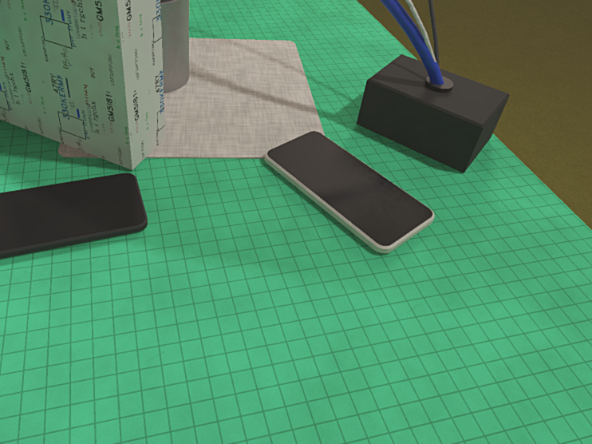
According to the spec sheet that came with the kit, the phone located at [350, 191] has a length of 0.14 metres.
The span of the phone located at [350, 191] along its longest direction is 0.14 metres.
